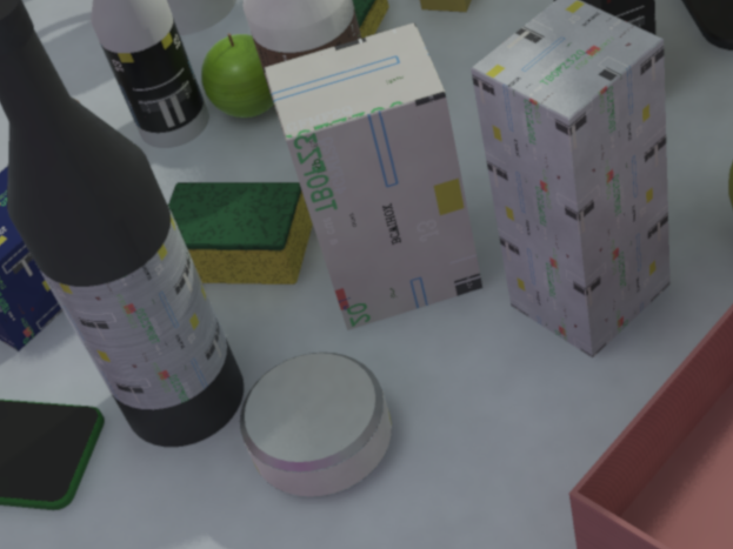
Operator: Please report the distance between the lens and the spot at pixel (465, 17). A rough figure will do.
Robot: 105 cm
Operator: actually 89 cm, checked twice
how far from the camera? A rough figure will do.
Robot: 89 cm
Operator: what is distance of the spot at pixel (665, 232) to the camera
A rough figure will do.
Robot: 68 cm
